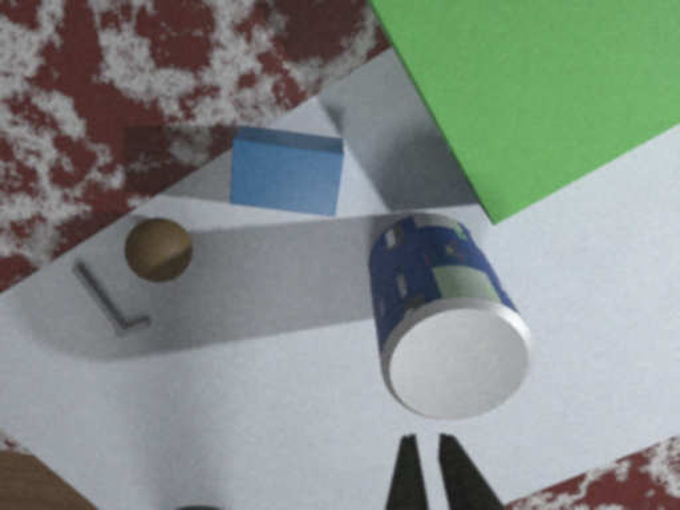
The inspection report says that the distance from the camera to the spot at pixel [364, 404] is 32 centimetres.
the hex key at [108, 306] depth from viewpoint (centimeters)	28.1
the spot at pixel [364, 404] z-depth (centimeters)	32
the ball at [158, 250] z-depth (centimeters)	24
